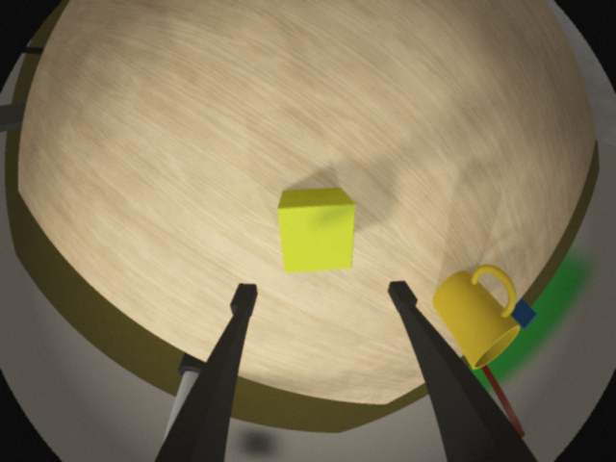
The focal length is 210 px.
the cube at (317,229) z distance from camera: 0.133 m.
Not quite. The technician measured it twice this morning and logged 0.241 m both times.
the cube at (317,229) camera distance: 0.241 m.
